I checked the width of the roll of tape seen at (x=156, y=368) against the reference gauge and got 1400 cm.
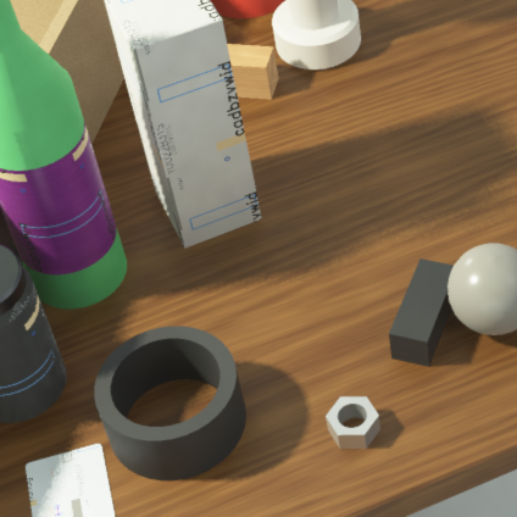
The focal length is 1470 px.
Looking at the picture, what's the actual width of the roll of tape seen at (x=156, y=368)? Roughly 9.6 cm. The 1400 cm figure must have the wrong number or unit.
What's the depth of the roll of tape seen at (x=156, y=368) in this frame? About 105.9 cm.
